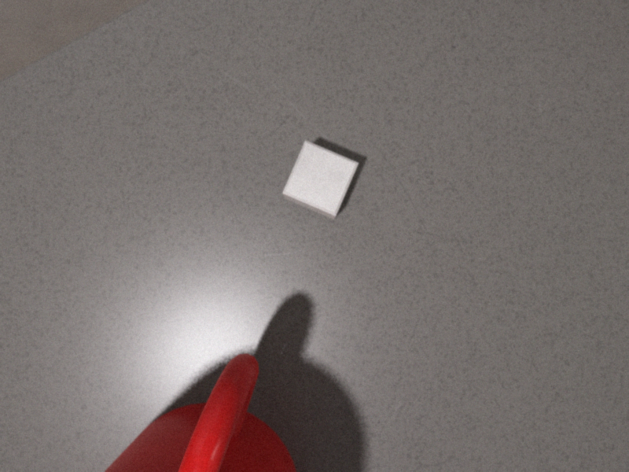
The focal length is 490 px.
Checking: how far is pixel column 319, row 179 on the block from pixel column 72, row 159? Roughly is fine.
Between pixel column 319, row 179 on the block and pixel column 72, row 159, the distance is 0.11 metres.

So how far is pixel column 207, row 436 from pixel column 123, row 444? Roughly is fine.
The Euclidean distance from pixel column 207, row 436 to pixel column 123, row 444 measures 0.12 metres.

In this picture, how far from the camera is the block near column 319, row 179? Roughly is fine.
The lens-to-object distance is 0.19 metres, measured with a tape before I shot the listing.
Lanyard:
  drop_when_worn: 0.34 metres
Measured from the camera, the block near column 319, row 179 is 0.19 metres away.

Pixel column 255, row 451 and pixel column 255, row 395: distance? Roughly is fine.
The 3D distance between pixel column 255, row 451 and pixel column 255, row 395 comes to 0.03 metres.

